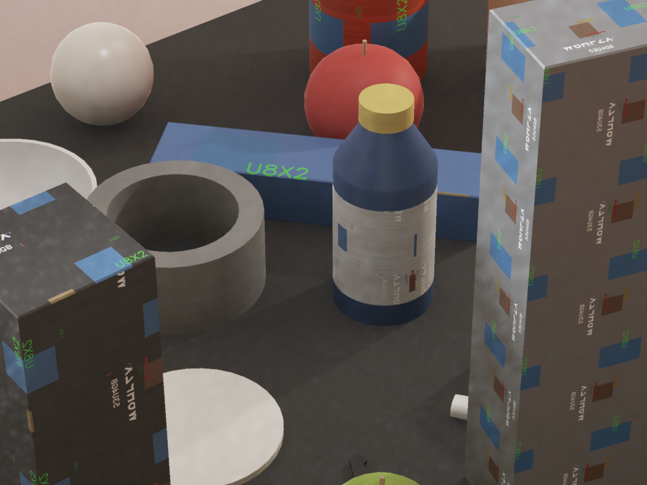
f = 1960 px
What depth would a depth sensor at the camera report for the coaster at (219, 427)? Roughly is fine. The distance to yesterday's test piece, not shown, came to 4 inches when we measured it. roughly 41 inches
